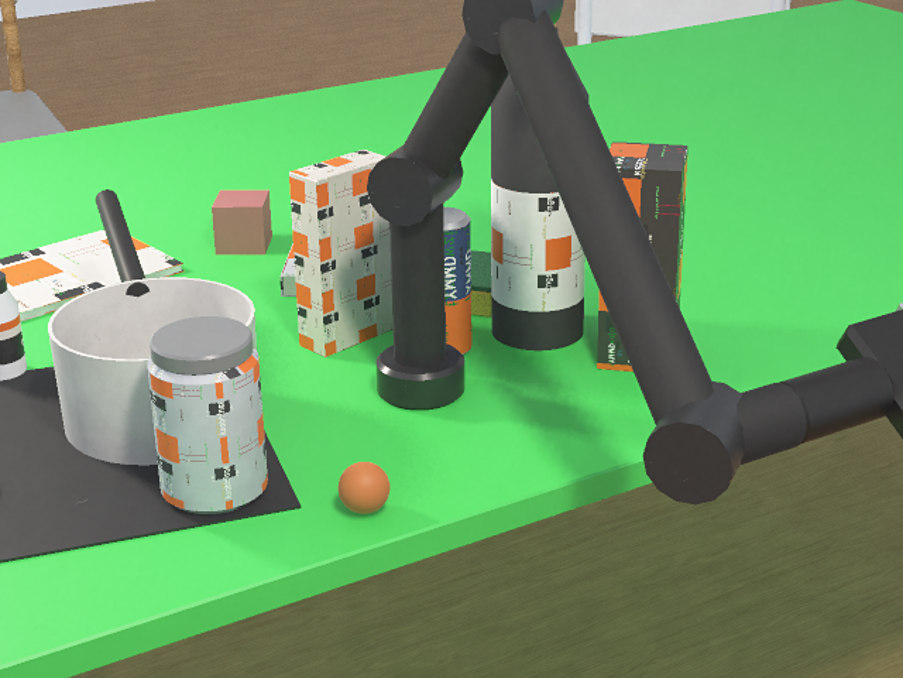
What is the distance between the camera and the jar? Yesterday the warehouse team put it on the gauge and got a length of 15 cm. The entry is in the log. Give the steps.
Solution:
Physical span = 15.0 cm (your figure)
Edges: (198, 316), (219, 512)
Apparent span = √((219 − 198)² + (512 − 316)²) = 197 px
Focal length ≈ 1560 px
Depth = focal length × physical span ÷ apparent span = 1560 × 15.0 ÷ 197 = 118.8 cm
